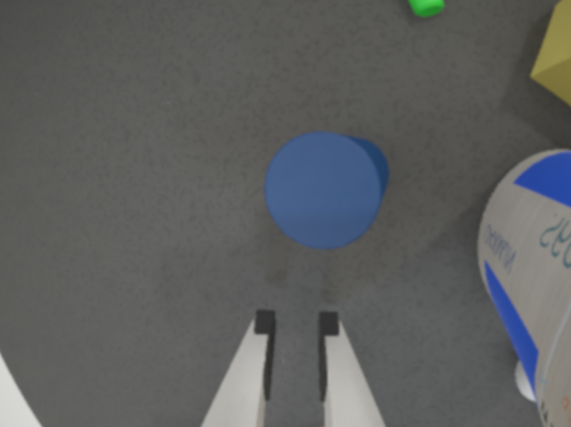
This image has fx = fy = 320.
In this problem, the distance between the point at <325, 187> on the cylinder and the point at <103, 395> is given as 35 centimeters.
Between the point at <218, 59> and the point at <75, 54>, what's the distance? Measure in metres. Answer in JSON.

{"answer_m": 0.131}

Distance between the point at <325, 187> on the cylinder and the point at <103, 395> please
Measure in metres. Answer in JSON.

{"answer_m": 0.35}

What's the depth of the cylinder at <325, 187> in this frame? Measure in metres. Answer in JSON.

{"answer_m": 0.084}

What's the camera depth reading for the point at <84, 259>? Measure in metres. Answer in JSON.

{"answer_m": 0.225}

